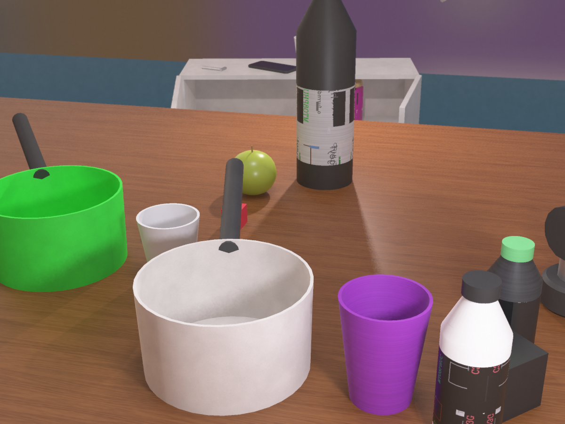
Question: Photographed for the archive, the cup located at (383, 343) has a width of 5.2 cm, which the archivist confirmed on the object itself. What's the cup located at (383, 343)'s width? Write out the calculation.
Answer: True size: about 5.2 cm (given)
Answer: 5.2 cm
